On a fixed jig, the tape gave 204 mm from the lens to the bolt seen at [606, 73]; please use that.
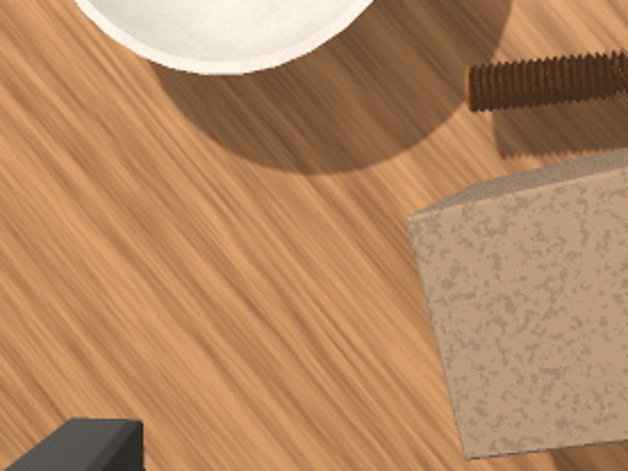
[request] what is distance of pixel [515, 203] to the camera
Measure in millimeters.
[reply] 166 mm.
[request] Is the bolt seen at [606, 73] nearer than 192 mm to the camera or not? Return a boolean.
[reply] False
